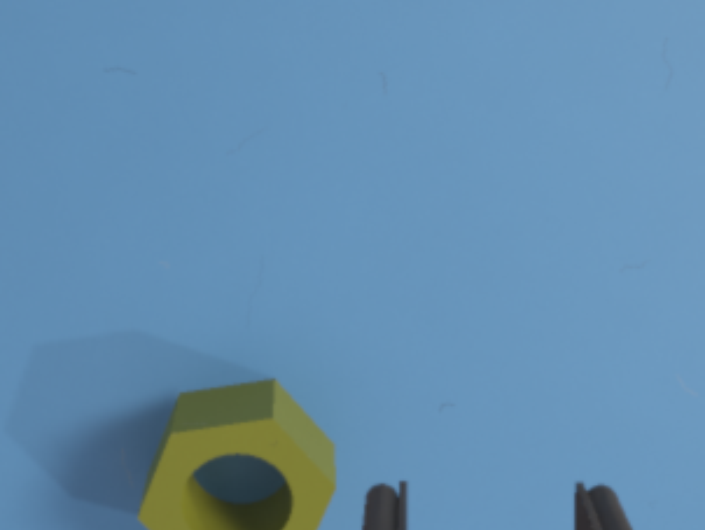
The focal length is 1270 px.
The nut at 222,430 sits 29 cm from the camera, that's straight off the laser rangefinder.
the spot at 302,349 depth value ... 30.7 cm
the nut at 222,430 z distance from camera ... 29 cm
